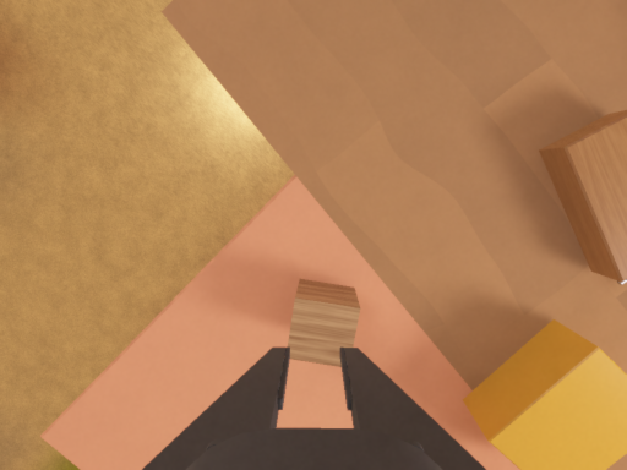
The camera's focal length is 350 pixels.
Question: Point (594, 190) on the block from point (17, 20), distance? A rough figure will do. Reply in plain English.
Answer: ~154 centimetres

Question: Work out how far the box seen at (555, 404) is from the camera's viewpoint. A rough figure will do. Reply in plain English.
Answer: About 21 centimetres.

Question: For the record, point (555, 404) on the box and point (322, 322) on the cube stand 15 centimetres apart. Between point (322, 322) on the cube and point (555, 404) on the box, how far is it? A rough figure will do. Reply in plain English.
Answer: 15 centimetres

